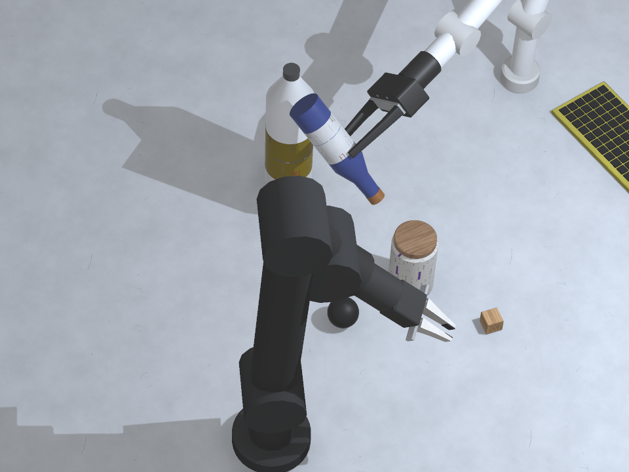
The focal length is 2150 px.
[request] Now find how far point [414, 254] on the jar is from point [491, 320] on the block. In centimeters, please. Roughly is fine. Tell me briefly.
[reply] Around 19 cm, point to point.
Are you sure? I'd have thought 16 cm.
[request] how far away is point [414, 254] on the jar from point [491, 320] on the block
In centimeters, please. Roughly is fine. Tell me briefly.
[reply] 19 cm
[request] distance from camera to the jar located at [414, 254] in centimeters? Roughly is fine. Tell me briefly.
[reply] Its depth is about 374 cm.
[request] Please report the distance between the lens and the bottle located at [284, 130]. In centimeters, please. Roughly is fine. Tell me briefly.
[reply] It's 383 cm away.
